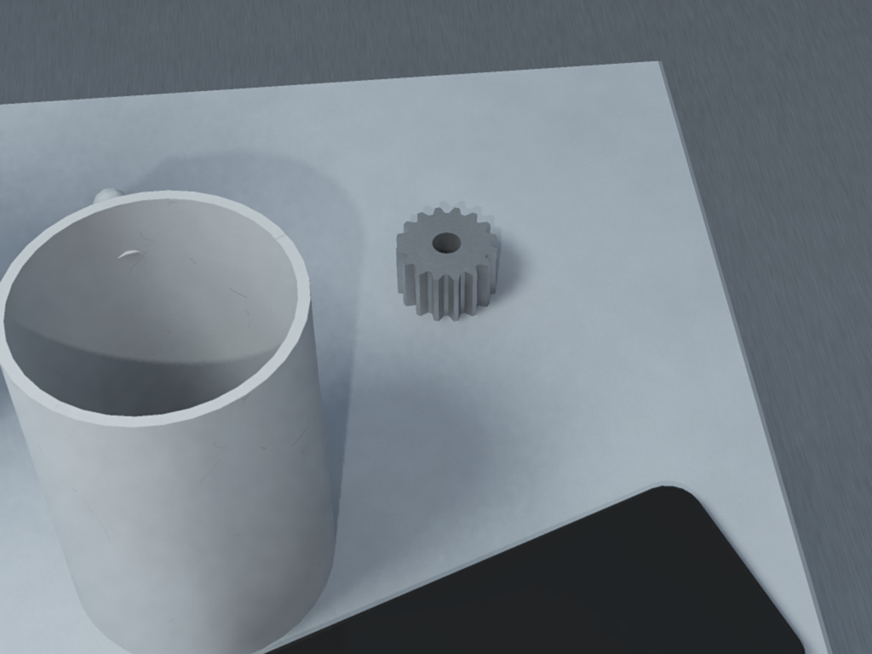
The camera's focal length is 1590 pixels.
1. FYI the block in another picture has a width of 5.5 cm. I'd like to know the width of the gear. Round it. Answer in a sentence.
That'd be about 3 cm.
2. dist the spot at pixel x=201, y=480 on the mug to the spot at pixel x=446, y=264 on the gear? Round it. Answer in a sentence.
It comes to 16 cm.
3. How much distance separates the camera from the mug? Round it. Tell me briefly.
Roughly 38 cm from the viewpoint.
